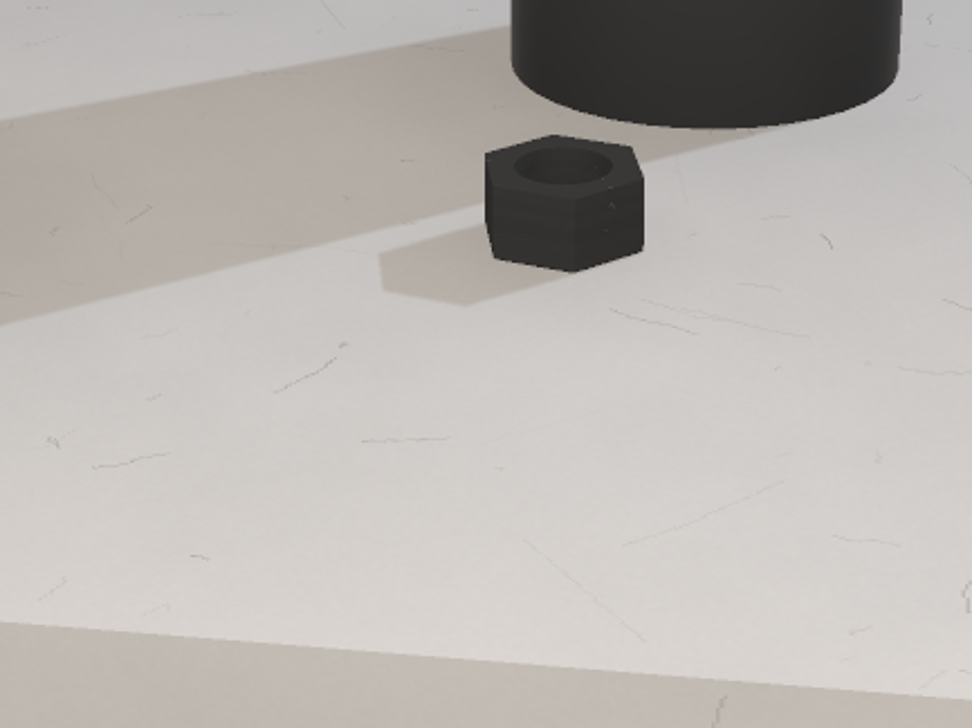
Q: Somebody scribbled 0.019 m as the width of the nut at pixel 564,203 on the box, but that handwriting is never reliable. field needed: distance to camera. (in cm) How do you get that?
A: True span: about 2.0 cm
Endpoints: (486, 204), (643, 204)
Span in the image = 643 - 486 = 157 px
Focal length: about 2340 px
Depth = focal length * true span / span in the image = 2340 * 2.0 / 157 = 29.8 cm
